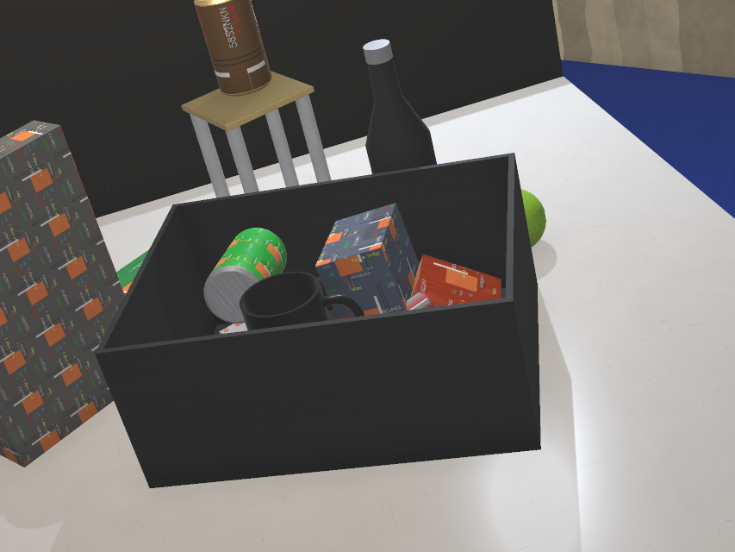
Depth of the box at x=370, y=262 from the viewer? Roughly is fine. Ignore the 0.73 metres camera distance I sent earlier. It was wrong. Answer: 1.18 metres
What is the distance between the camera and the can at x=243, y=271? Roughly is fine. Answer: 1.23 metres
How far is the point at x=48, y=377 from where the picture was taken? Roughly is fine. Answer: 1.3 metres
